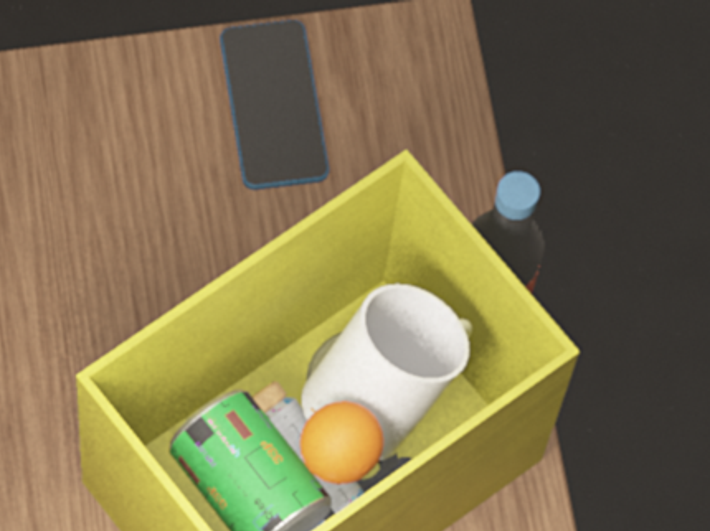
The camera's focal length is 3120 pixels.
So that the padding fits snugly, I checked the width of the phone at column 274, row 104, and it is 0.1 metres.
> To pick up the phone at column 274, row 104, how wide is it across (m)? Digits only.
0.1
